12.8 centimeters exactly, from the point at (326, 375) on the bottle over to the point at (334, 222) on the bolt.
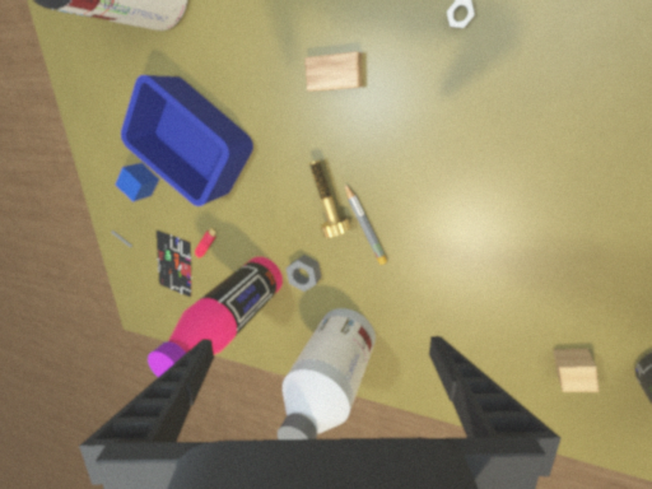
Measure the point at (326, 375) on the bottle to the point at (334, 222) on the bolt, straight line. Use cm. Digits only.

12.8

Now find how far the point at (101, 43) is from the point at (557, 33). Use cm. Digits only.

39.4

